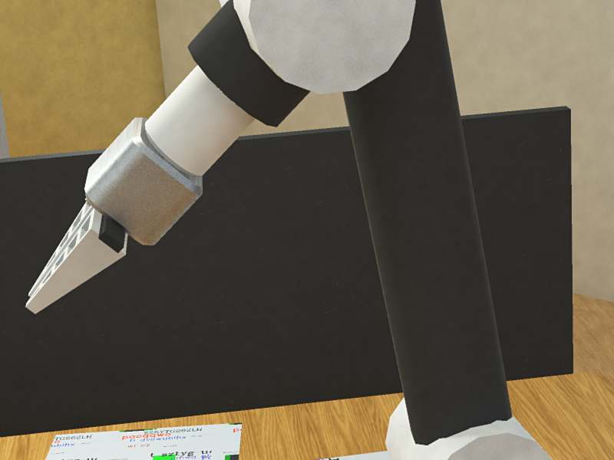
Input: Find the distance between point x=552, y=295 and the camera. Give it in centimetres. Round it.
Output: 163 cm
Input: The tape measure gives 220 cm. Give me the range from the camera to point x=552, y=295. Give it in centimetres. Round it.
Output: 220 cm
